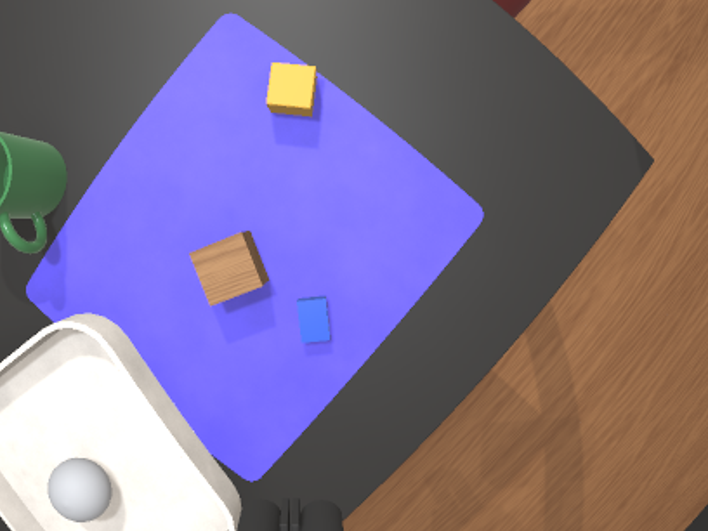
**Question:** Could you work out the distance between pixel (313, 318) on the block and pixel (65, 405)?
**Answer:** 10.2 inches

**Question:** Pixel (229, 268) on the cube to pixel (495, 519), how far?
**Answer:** 48.4 inches

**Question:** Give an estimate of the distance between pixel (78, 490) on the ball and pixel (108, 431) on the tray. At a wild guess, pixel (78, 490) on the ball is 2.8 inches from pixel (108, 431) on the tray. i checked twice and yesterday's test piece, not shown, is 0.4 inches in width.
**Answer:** 2.7 inches

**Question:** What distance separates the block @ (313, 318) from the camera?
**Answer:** 17 inches

